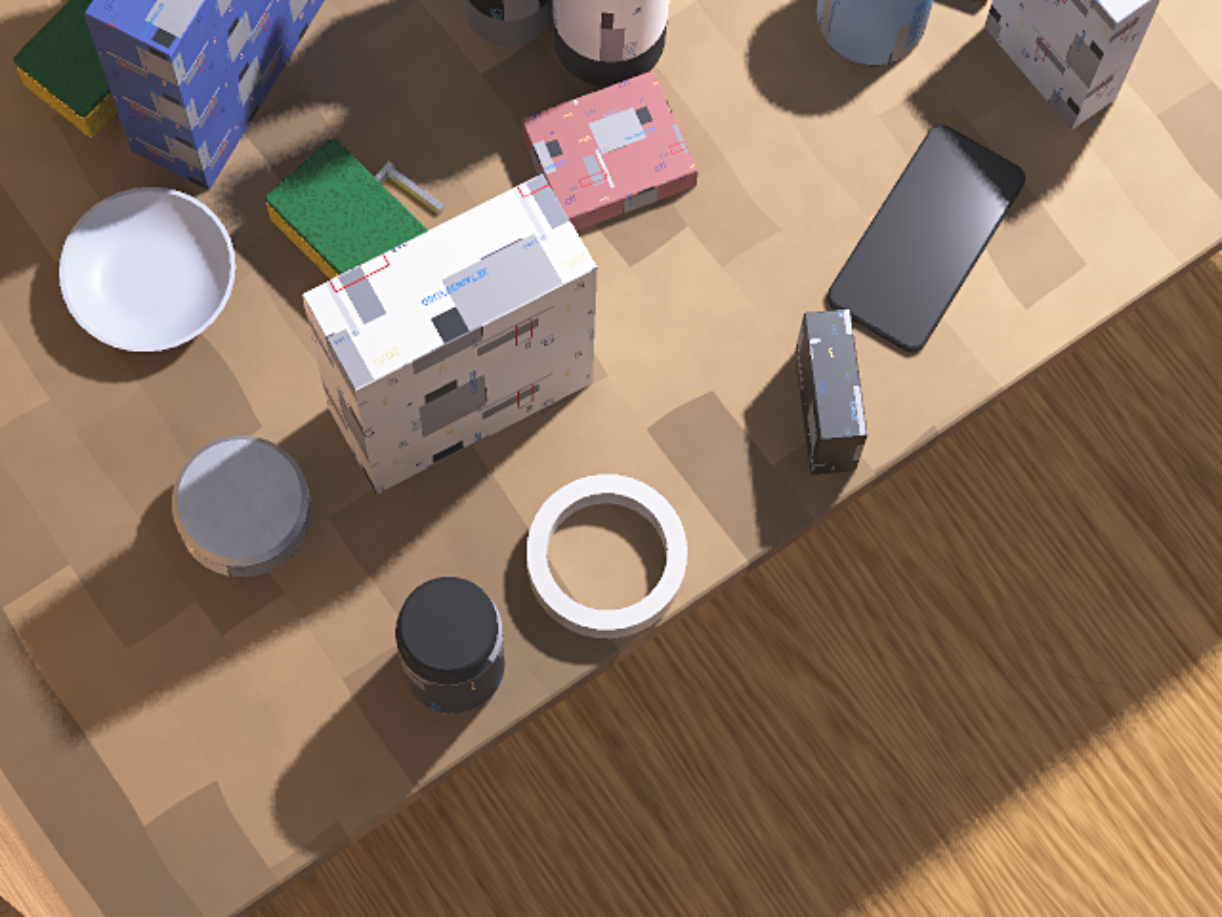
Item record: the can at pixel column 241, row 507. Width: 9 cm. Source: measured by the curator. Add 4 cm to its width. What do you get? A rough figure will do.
13 cm
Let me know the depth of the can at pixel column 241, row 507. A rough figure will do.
about 195 cm
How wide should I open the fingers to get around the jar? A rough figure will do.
about 7 cm
